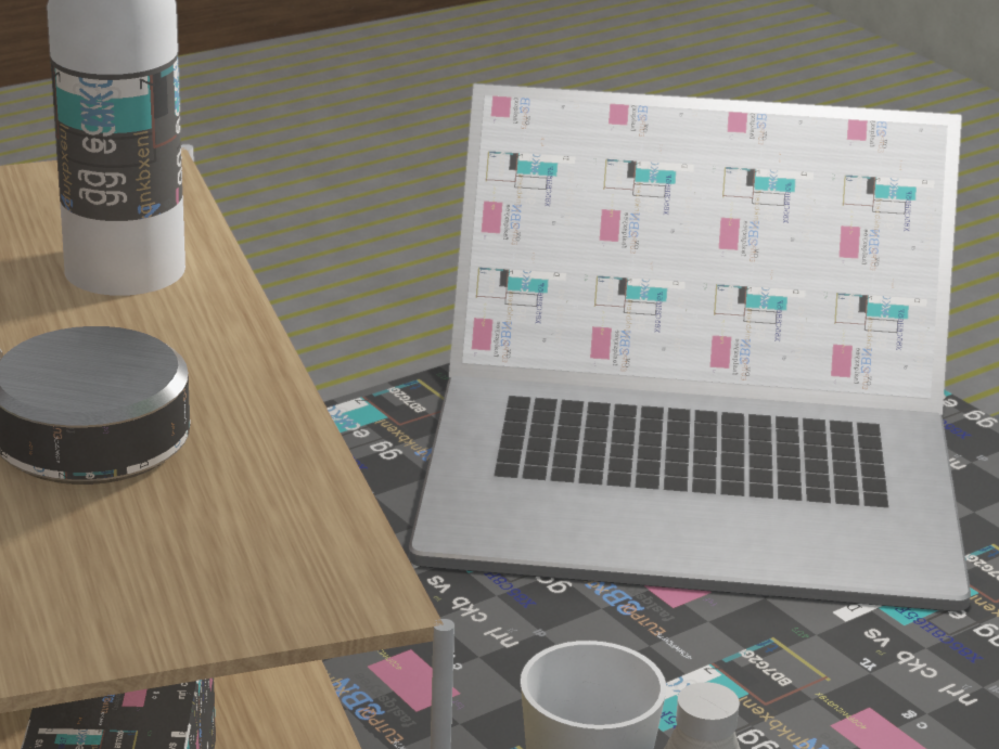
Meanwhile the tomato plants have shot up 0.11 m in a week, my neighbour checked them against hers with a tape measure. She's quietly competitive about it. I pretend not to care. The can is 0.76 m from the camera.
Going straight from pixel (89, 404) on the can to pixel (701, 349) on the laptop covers 0.63 m.
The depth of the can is 0.76 m.
